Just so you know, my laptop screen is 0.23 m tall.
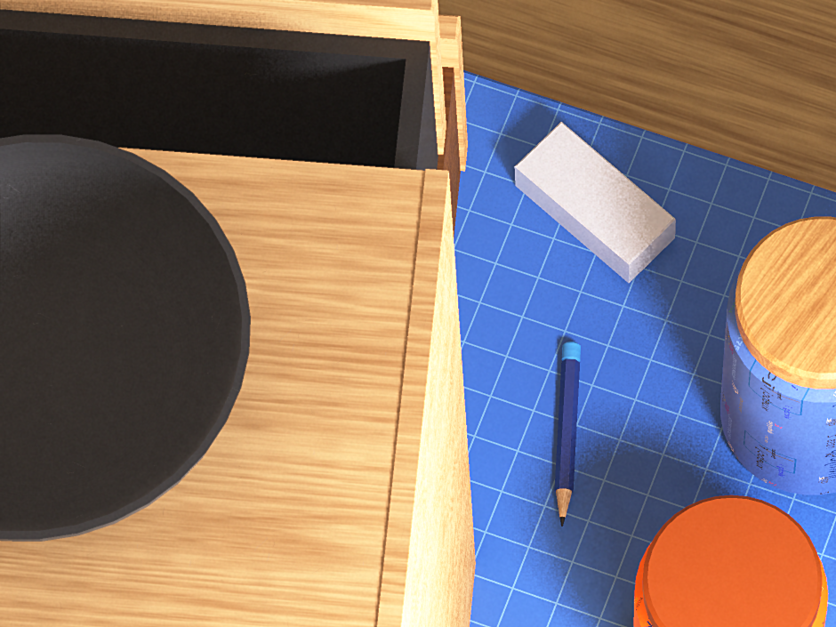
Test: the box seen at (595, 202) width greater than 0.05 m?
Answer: no
